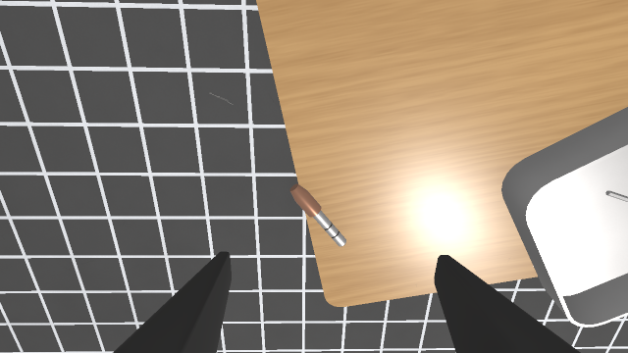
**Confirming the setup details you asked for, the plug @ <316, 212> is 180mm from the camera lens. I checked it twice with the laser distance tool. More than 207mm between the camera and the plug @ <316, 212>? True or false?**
False.

